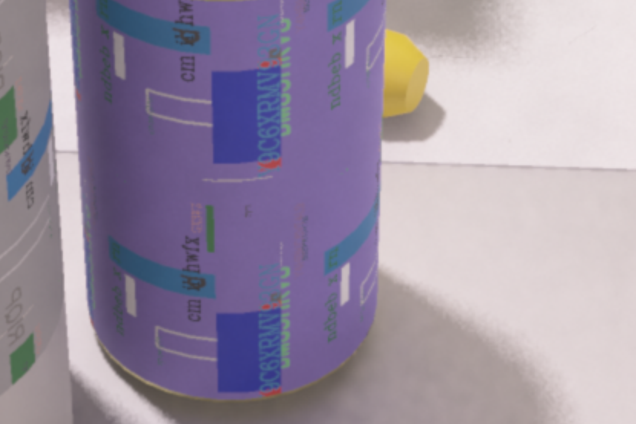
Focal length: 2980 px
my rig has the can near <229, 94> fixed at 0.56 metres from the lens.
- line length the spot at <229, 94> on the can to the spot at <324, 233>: 0.046 metres
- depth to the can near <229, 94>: 0.56 metres
